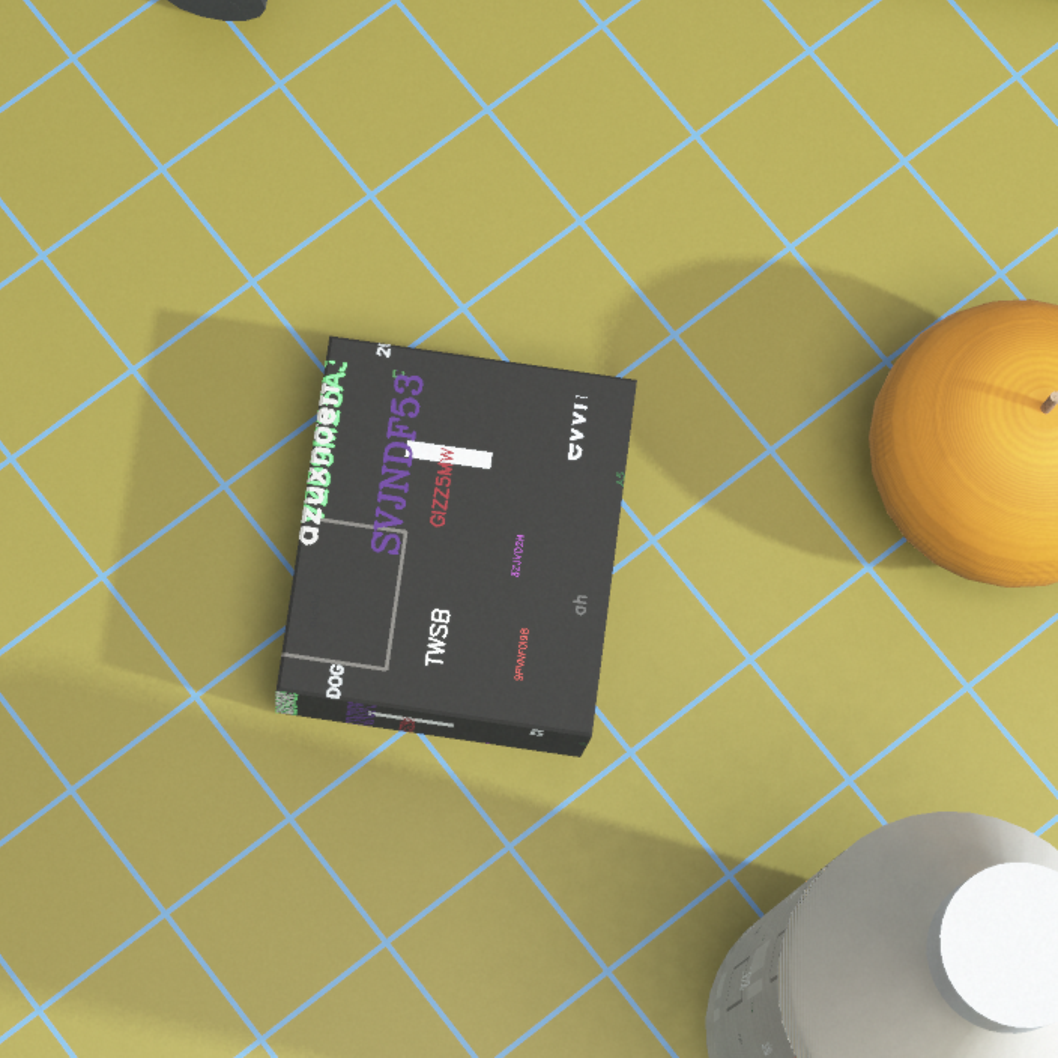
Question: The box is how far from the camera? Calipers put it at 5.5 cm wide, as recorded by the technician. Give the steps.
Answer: Actual size ≈ 5.5 cm (from the question)
Opposite edges: (301, 524), (612, 569)
Apparent size = √((612 - 301)² + (569 - 524)²) = 314 px
Focal length ≈ 3330 px
Distance from the camera = focal length × actual size / apparent size = 3330 × 5.5 / 314 = 58.3 cm
